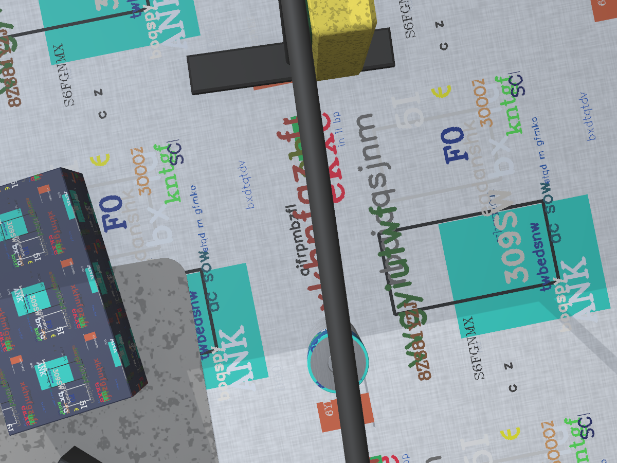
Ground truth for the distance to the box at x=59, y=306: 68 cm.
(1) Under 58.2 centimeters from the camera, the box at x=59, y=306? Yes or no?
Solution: no
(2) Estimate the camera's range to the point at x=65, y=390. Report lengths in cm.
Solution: about 67.9 centimeters
